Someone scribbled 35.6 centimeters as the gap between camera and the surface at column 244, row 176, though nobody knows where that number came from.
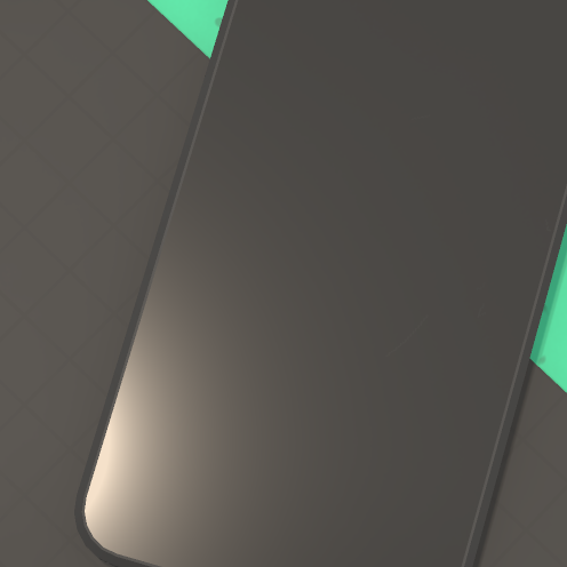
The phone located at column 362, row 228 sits 50.5 centimeters from the camera.
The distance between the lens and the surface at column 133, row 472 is 49.8 centimeters.
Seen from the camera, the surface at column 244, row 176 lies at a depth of 50.7 centimeters.
